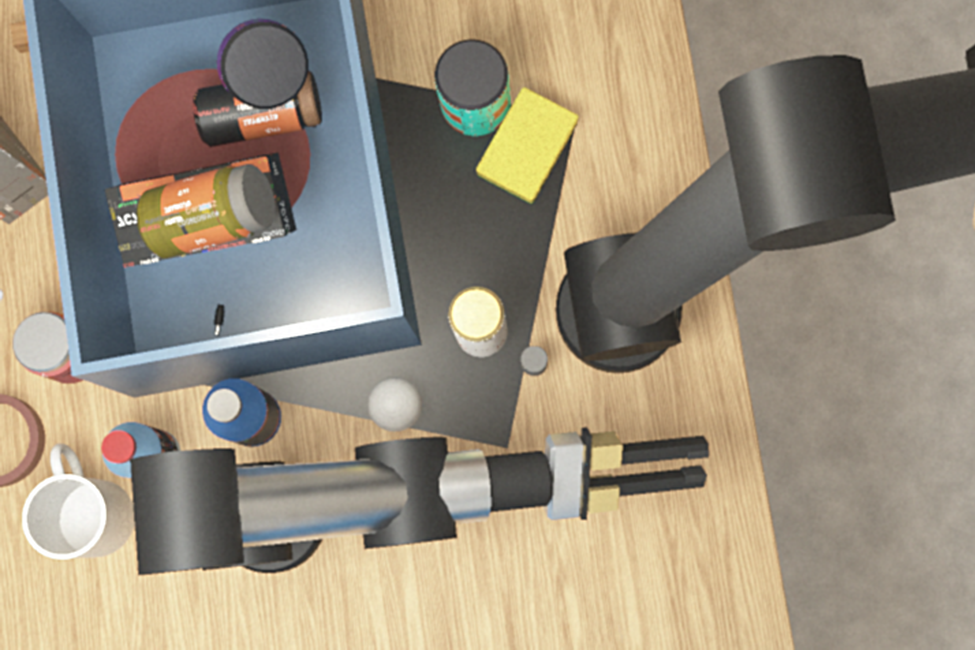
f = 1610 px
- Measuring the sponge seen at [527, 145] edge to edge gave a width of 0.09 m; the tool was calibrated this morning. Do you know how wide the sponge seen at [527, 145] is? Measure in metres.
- 0.09 m
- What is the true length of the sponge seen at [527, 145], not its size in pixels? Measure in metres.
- 0.14 m
